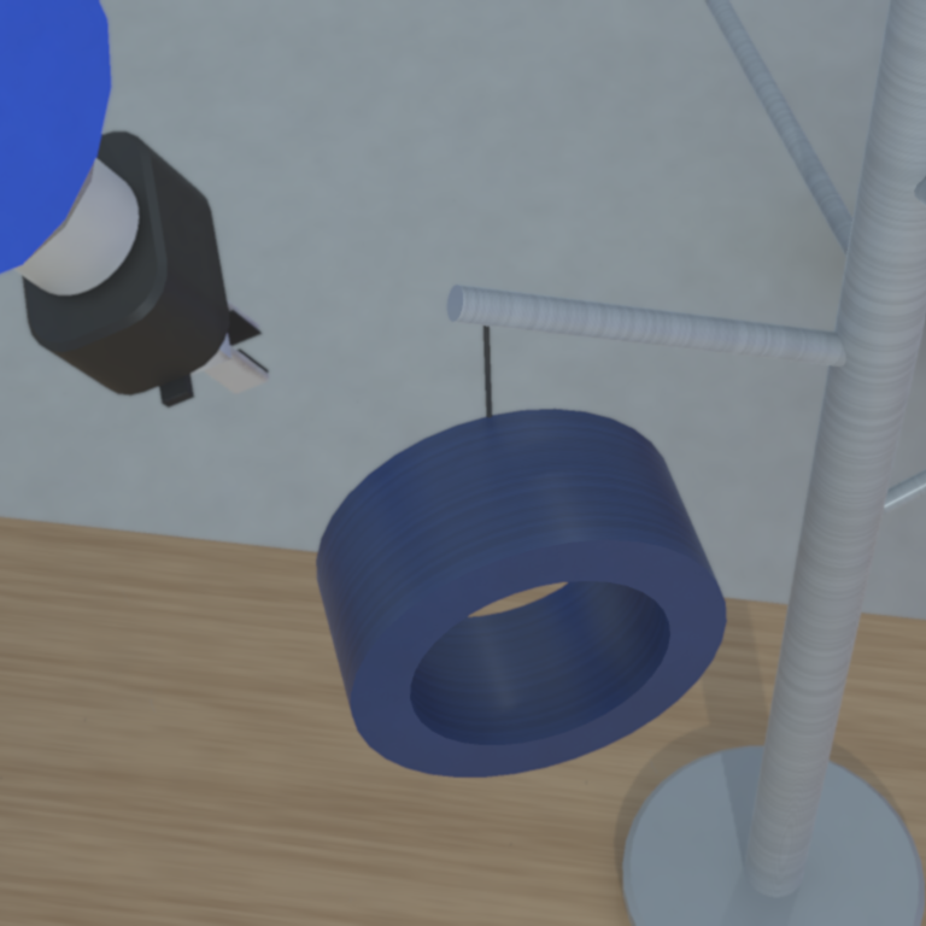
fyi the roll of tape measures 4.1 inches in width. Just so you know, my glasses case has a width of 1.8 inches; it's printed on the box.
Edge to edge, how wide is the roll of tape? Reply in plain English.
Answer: 4.1 inches wide.
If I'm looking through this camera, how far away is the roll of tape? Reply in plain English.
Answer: 18.9 inches from the camera.
